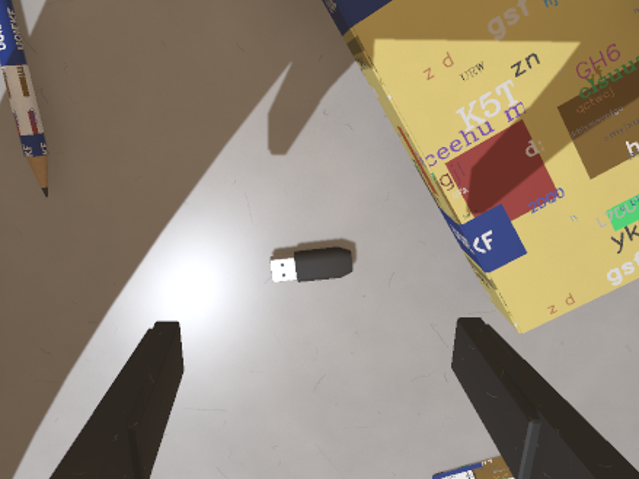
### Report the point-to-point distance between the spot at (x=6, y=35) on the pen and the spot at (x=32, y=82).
roughly 0.021 m

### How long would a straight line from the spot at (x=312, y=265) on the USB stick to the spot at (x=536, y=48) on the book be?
roughly 0.126 m

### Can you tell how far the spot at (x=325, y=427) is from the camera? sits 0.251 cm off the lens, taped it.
Roughly 0.251 m. The 0.251 cm figure must have the wrong number or unit.

